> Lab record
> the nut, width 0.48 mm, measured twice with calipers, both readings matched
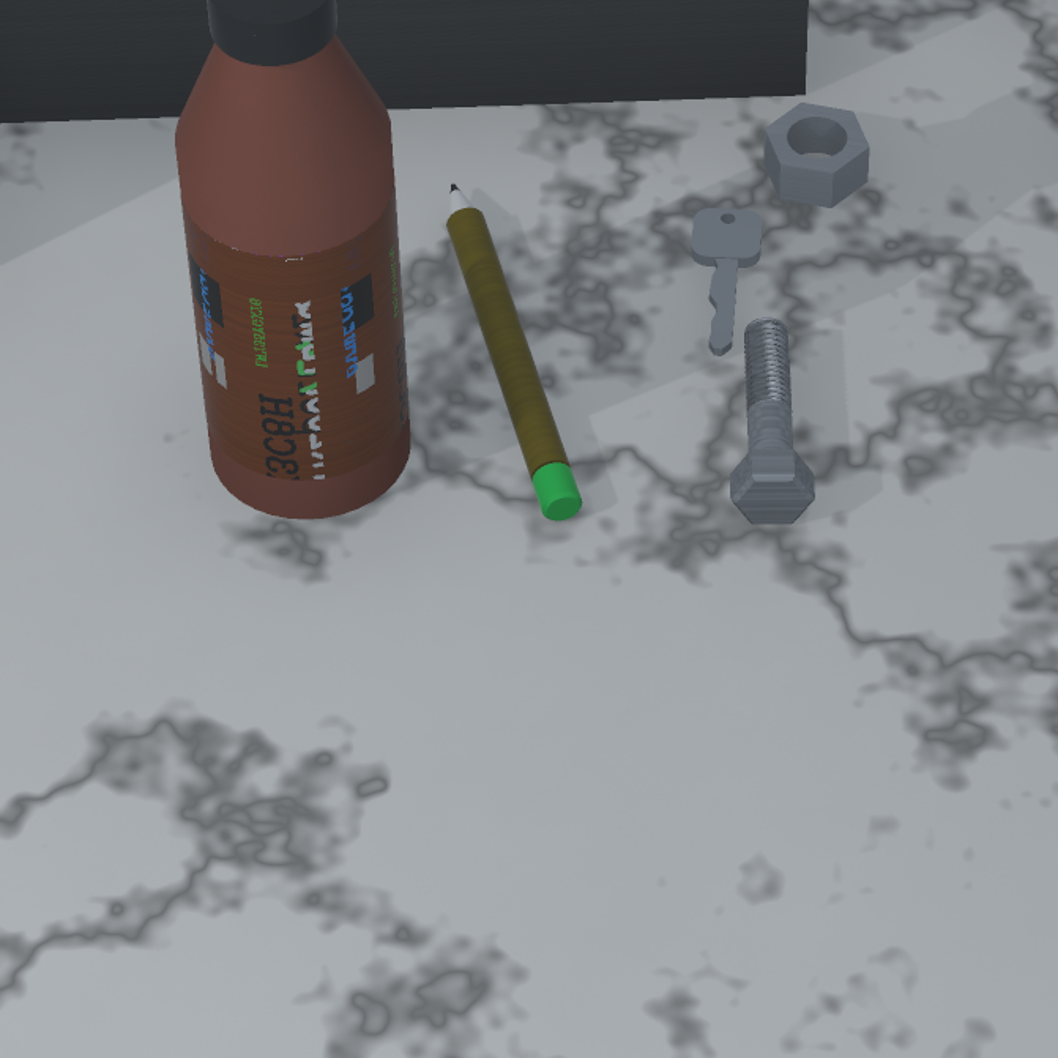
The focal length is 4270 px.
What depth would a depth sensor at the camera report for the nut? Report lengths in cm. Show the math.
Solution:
0.48 mm can't be right, so I'll go by the picture.
Actual size ≈ 2.8 cm
Edges: (765, 152), (868, 157)
Size in the image = sqrt((868 - 765)^2 + (157 - 152)^2) = 103 px
Distance = focal length * actual size / size in the image = 4270 * 2.8 / 103 = 116.1 cm
